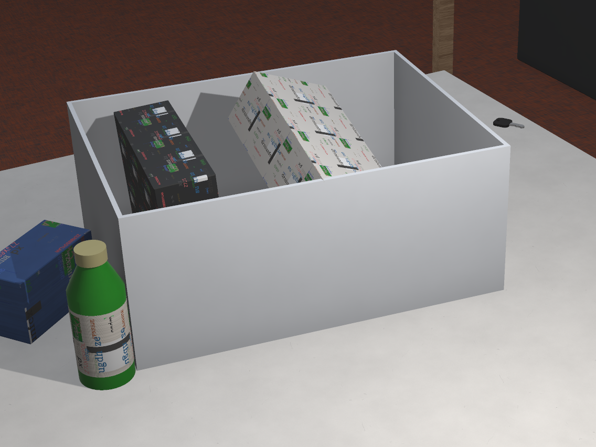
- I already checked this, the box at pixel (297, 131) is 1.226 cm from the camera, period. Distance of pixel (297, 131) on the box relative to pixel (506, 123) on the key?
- 0.539 m.
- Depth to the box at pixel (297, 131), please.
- Roughly 1.226 m. The 1.226 cm figure must have the wrong number or unit.
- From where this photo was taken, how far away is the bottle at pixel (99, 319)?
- 1.138 m.
